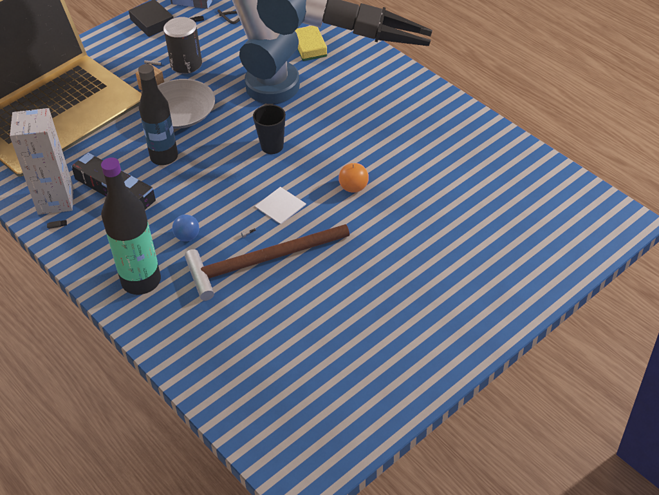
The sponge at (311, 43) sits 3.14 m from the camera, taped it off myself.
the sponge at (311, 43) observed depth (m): 3.14
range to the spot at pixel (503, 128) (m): 2.9
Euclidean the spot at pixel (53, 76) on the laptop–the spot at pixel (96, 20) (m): 1.92
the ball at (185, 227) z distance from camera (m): 2.6
